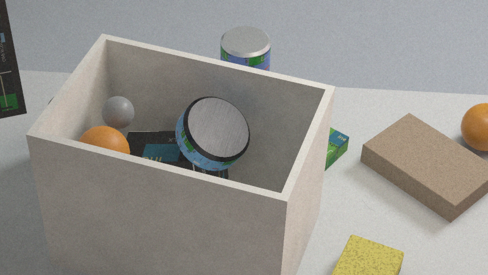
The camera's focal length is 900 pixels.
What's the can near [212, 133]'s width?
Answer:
83 mm
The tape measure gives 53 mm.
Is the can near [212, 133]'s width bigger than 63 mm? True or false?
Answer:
false
